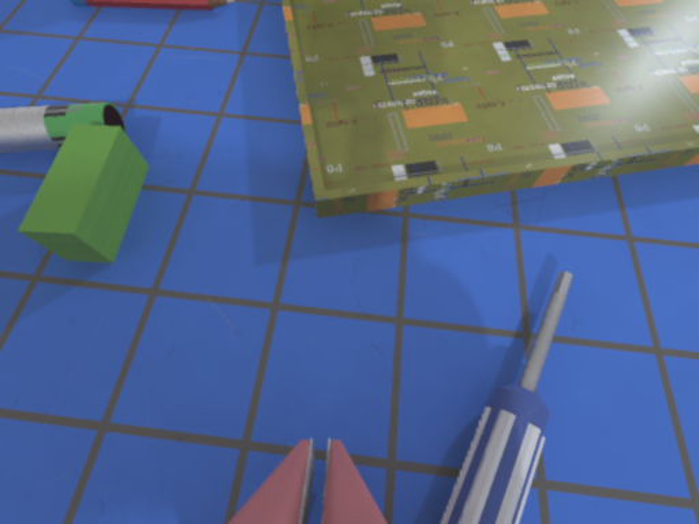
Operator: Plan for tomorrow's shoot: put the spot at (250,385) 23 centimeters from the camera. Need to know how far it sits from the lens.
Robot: ~12.4 centimeters.
